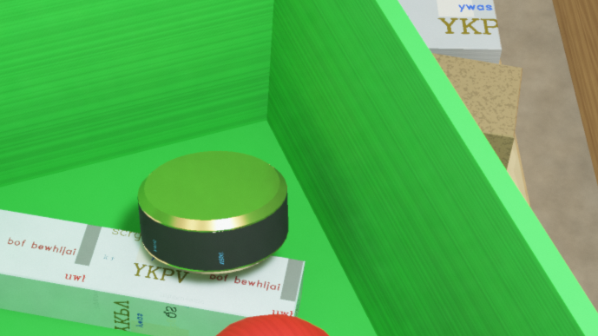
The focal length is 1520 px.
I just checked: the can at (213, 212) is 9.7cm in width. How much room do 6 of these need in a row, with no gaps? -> 58.2cm
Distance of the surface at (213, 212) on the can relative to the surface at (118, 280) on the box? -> 8.4cm
